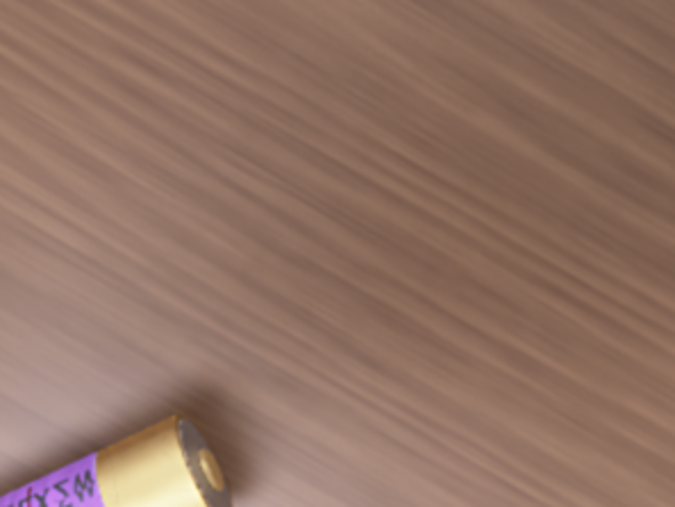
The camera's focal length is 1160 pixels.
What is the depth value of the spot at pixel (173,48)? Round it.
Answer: It's 19 centimeters away.
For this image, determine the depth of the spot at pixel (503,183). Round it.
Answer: Its depth is about 19 centimeters.
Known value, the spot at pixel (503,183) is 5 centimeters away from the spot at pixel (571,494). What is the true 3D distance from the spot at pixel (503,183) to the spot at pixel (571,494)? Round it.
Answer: I'll go with the given 5 centimeters.
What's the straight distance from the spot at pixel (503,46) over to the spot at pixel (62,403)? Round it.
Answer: 9 centimeters
